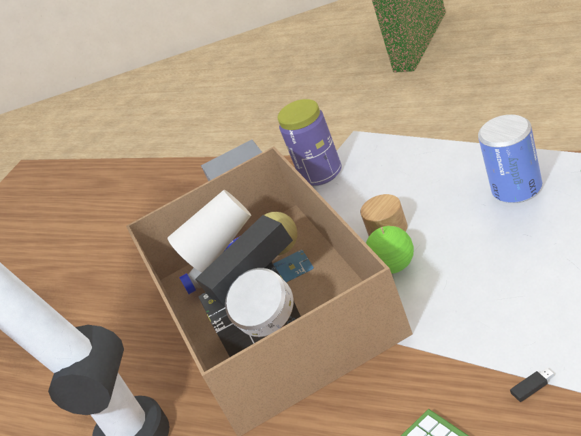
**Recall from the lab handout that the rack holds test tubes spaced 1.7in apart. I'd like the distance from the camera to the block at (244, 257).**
I'd estimate 46.1in.

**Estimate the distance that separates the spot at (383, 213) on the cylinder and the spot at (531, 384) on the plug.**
About 14.3in, straight-line.

